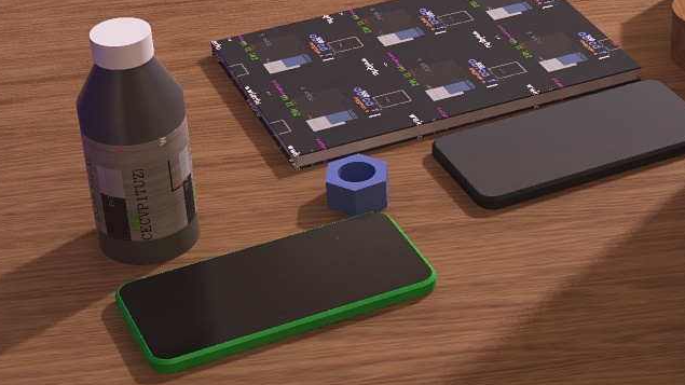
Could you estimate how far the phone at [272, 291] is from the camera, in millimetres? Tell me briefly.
That's 885 millimeters.

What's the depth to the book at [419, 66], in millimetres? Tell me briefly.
Somewhere near 1063 millimeters.

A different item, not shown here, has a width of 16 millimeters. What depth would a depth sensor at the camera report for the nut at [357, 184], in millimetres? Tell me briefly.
It's 945 millimeters away.

